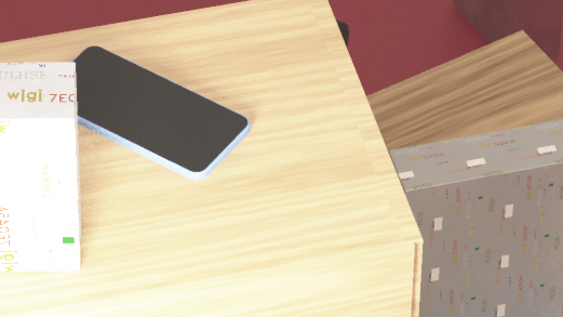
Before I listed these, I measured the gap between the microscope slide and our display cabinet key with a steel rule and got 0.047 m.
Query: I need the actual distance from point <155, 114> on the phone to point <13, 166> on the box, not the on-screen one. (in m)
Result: ~0.22 meters.
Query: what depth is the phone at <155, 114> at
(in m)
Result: ~2.92 meters.
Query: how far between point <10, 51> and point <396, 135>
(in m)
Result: ~0.74 meters.
